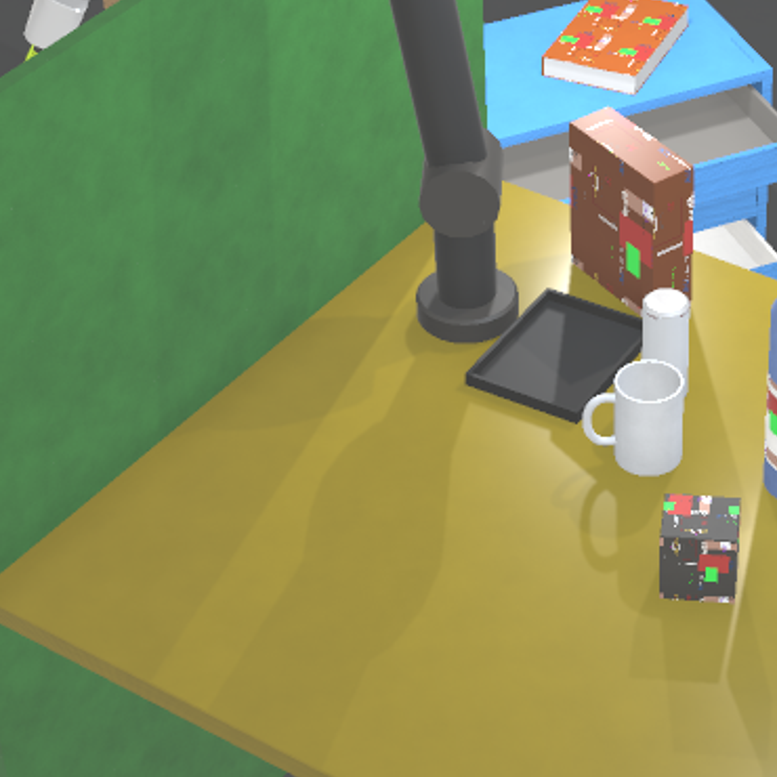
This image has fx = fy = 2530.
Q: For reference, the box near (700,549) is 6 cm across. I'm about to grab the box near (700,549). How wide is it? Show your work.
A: Actual span ≈ 6.0 cm (given)
No estimate is needed, so the answer is 6.0 cm.
